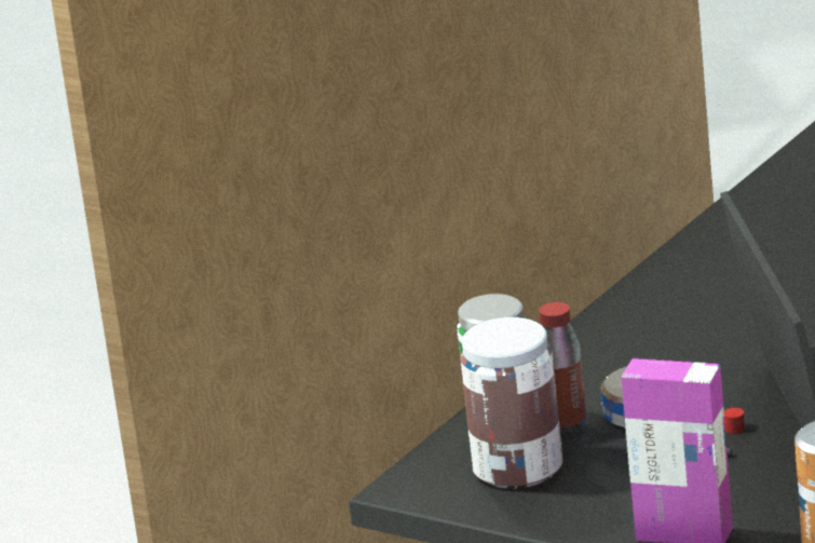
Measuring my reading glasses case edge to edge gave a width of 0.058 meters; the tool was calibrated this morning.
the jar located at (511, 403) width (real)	0.09 meters
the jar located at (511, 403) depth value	3.84 meters
